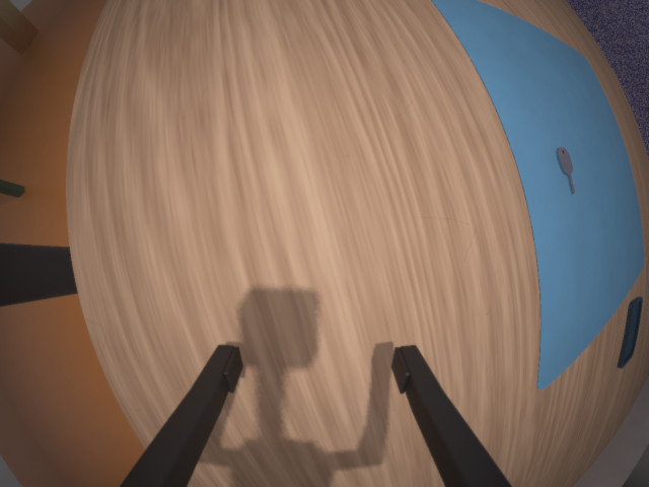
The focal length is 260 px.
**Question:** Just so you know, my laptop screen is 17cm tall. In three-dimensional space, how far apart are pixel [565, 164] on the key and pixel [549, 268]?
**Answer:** Straight line: 10.1cm.

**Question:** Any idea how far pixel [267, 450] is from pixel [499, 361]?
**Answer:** That's roughly 16.5cm.

